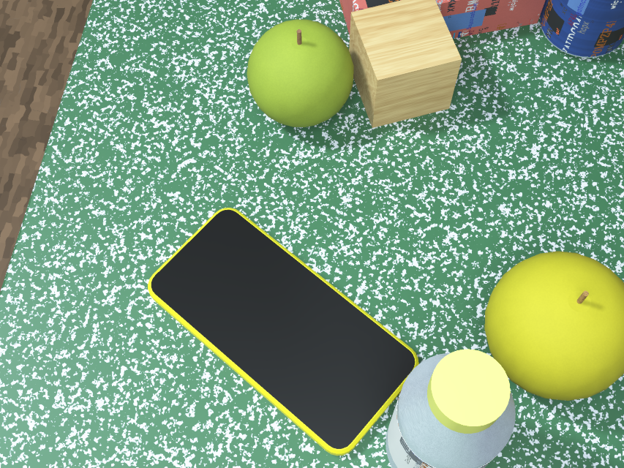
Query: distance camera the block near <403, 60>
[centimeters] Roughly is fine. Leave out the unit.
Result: 47
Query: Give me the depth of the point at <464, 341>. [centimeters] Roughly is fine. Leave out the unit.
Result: 45
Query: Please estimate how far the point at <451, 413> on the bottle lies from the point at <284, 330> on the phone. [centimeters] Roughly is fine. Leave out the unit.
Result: 14
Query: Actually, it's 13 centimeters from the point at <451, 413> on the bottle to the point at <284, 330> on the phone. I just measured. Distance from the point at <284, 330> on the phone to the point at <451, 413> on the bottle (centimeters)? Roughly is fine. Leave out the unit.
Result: 13
